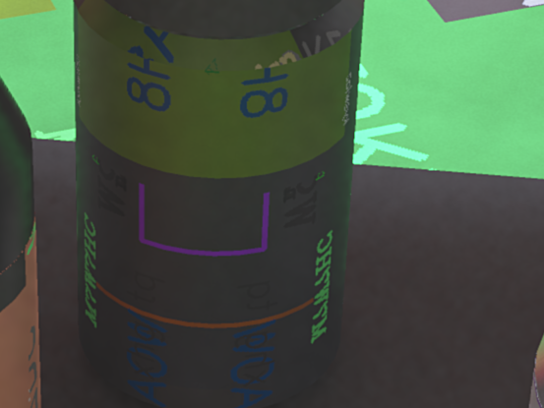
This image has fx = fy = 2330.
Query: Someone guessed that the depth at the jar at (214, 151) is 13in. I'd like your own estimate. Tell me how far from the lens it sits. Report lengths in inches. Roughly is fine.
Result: 20in
